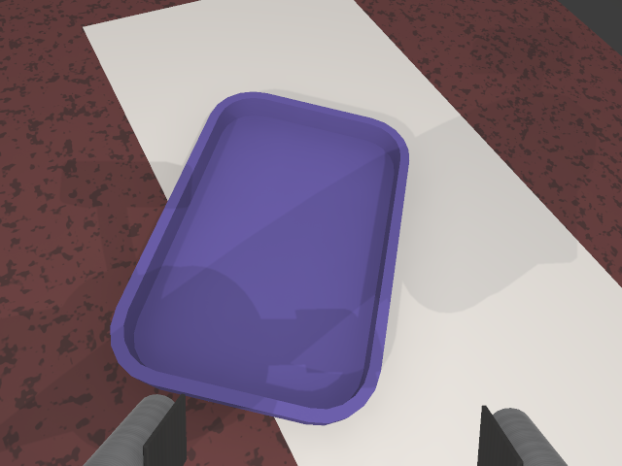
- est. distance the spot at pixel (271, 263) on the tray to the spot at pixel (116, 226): 9 cm
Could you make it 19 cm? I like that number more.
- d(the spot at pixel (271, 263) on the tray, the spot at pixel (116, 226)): 9 cm
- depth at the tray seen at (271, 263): 23 cm
